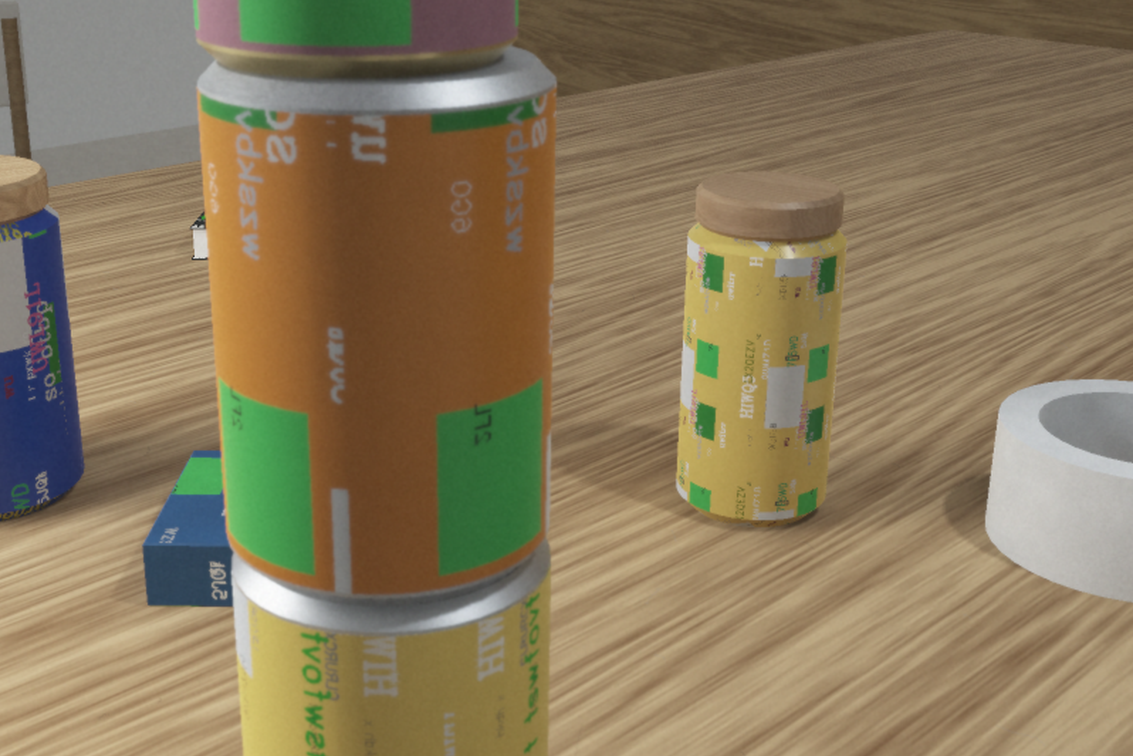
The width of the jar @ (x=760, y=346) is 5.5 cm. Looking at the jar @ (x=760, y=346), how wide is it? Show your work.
True size ≈ 5.5 cm (your figure)
So the width is 5.5 cm.
